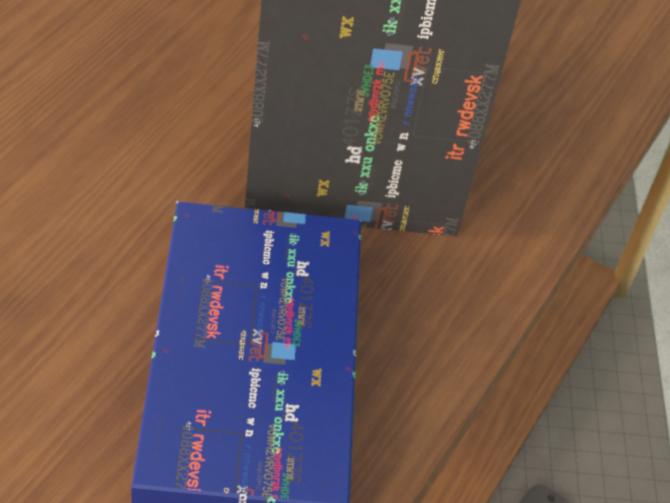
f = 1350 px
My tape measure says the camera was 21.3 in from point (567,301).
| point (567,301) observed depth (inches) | 21.3 |
